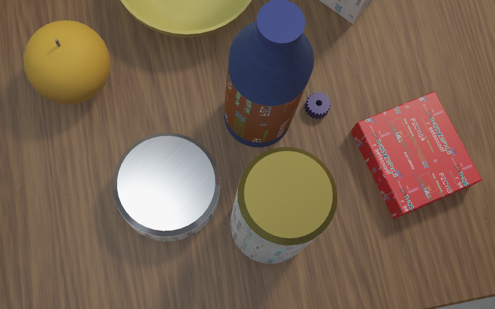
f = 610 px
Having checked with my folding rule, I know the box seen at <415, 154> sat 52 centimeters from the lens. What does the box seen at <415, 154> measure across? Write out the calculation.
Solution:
Distance = 52.0 cm (given)
Opposite edges: (371, 174), (457, 133)
Apparent span = sqrt((457 - 371)^2 + (174 - 133)^2) = 95 px
Actual span = distance * apparent span / focal length = 52.0 * 95 / 610 = 8.1 cm
